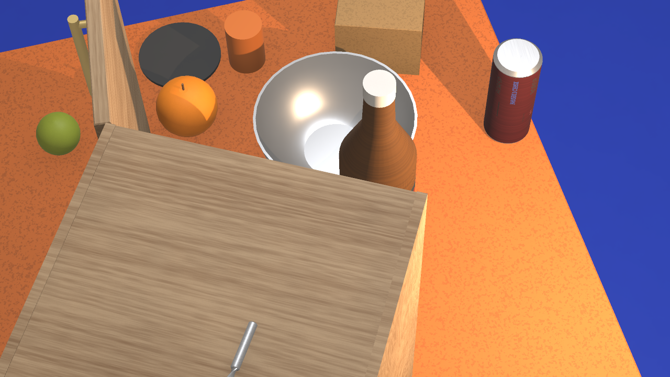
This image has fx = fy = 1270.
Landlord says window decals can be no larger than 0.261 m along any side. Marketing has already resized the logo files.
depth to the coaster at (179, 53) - 1.533 m
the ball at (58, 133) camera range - 1.423 m
